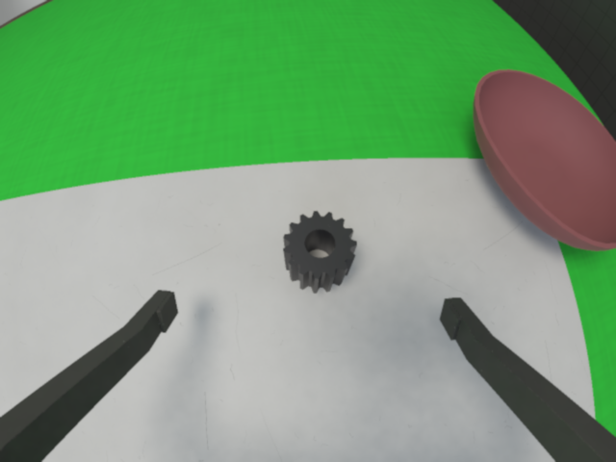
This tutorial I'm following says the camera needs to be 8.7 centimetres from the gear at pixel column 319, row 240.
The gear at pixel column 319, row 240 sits 15 centimetres from the camera.
